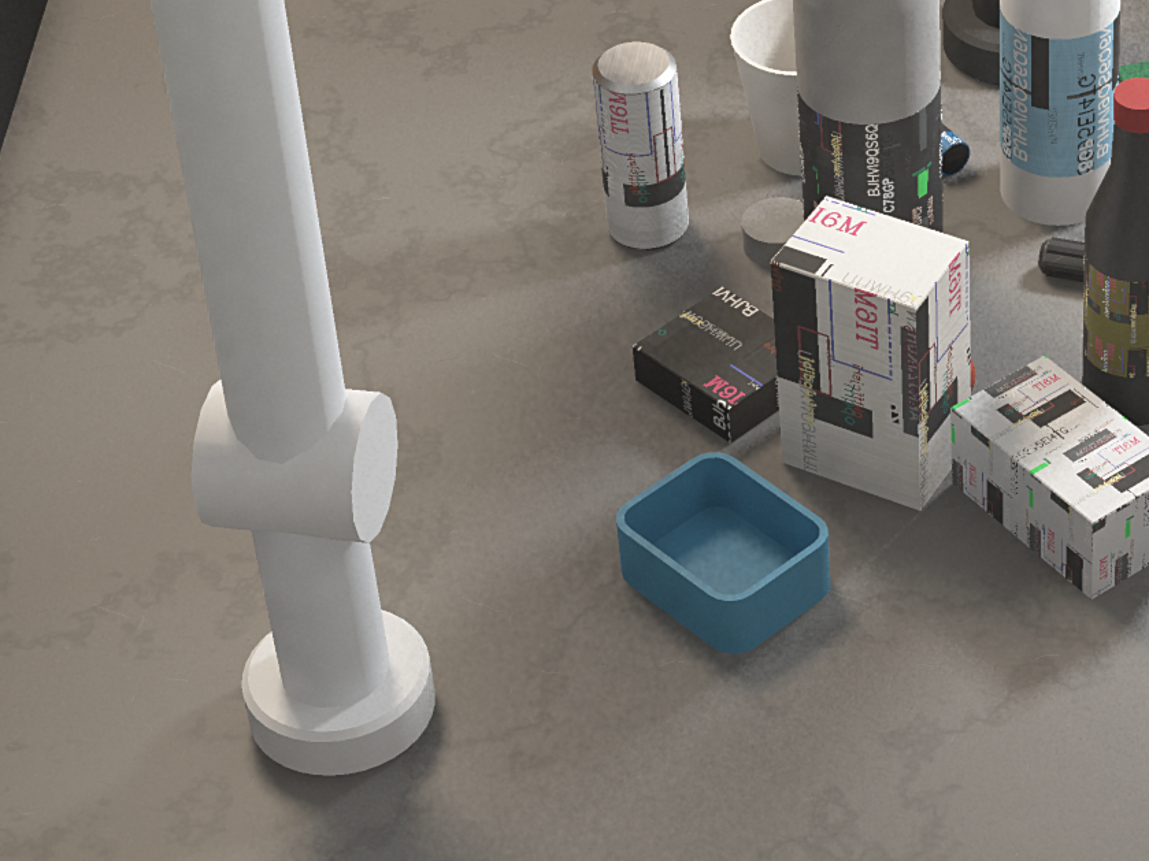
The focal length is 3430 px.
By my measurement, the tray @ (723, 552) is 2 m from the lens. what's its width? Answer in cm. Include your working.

Distance = 200.0 cm, as given
Endpoints: (643, 490), (804, 611)
Size in the image = √((804 − 643)² + (611 − 490)²) = 201 px
Actual size = distance × size in the image / focal length = 200.0 × 201 / 3430 = 11.7 cm
